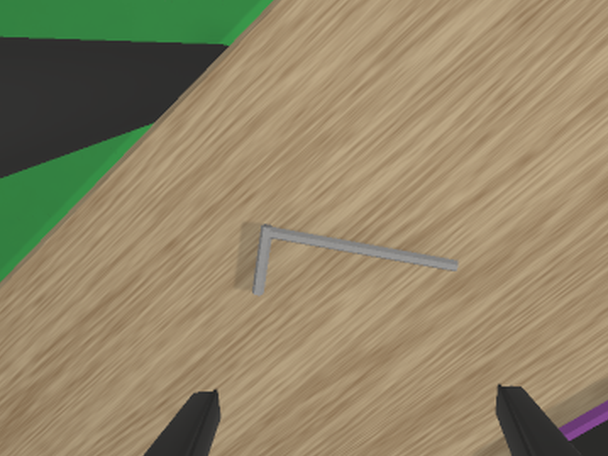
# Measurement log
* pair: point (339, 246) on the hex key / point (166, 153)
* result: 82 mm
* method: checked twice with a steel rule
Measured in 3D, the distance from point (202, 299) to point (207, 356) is 30 mm.
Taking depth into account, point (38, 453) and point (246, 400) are 113 mm apart.
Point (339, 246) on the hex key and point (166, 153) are 82 mm apart.
